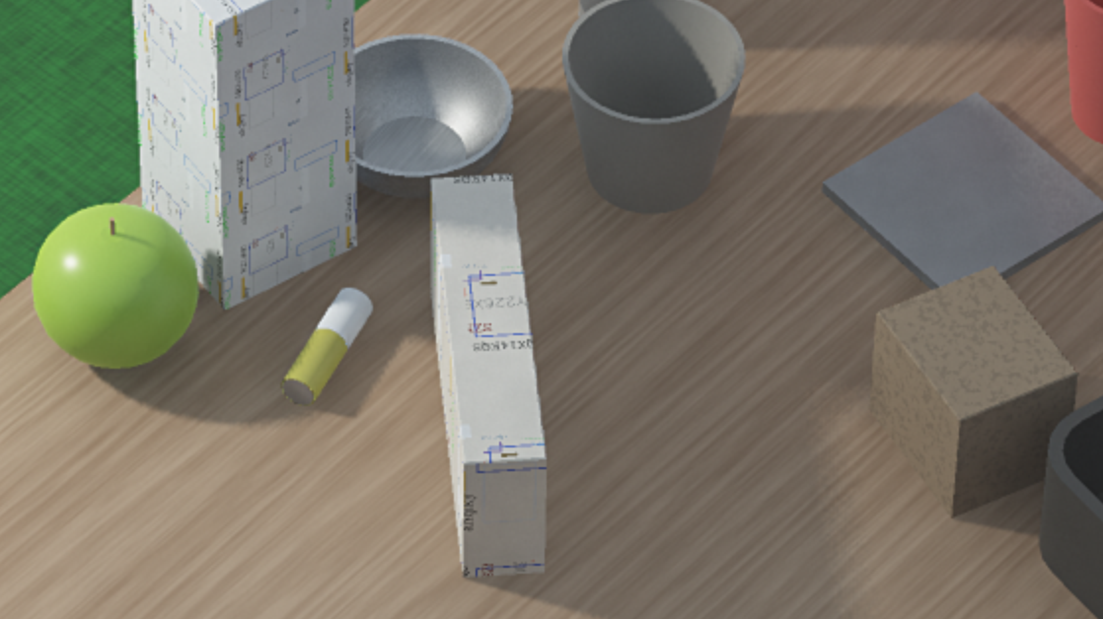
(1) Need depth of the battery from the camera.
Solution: The battery sits about 345 cm away.
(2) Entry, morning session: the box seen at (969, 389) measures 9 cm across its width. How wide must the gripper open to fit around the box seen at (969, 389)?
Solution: Using the given value, 9 cm.
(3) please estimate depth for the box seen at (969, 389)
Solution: Depth: 335 cm.
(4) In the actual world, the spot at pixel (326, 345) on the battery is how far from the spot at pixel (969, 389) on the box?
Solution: Straight line: 32 cm.
